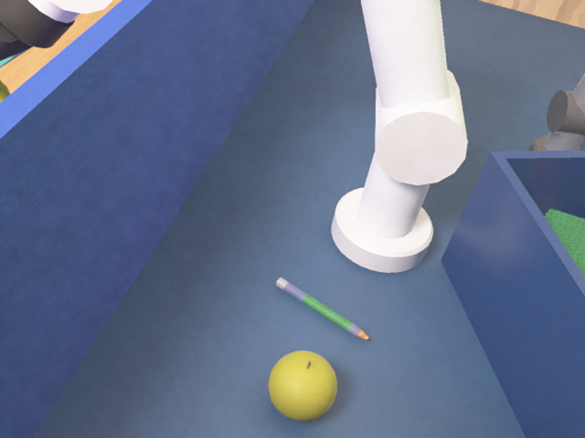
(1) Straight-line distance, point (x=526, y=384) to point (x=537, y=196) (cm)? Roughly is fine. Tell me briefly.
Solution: Around 21 cm, point to point.
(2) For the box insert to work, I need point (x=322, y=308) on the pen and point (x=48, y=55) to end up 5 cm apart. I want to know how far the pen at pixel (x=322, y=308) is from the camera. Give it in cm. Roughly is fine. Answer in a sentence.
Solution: That's 70 cm.
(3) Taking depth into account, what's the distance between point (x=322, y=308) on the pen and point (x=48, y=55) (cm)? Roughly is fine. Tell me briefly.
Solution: Straight line: 218 cm.
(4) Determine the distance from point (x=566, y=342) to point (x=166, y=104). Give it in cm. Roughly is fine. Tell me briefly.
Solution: Just about 43 cm.
